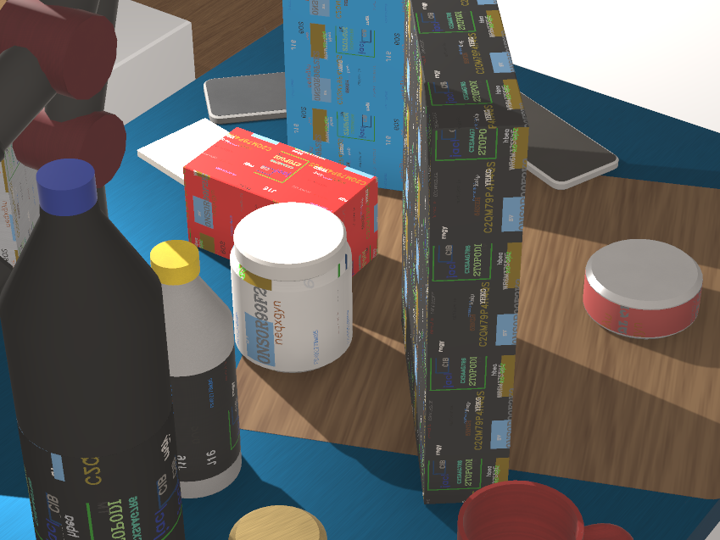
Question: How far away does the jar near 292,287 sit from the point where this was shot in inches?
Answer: 47.5 inches

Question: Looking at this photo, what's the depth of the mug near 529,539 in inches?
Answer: 41.5 inches

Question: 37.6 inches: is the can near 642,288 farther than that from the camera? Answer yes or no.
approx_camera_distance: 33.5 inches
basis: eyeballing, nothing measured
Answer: Yes

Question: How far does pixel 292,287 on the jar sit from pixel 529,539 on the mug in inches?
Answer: 10.2 inches

